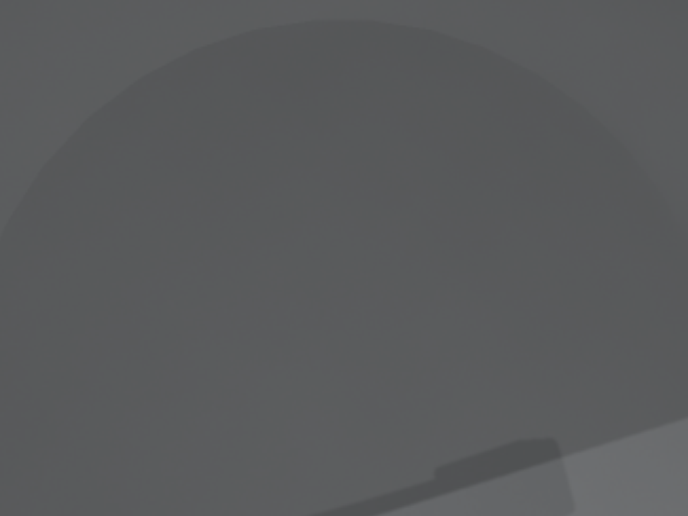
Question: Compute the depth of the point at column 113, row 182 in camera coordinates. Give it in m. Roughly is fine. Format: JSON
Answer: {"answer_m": 0.18}

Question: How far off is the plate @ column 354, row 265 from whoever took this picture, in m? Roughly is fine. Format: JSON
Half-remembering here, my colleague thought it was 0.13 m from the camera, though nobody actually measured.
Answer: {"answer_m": 0.18}

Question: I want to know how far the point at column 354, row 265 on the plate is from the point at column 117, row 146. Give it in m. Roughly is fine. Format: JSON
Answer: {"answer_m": 0.05}

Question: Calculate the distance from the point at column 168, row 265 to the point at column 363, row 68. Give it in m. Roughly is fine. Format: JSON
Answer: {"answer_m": 0.05}

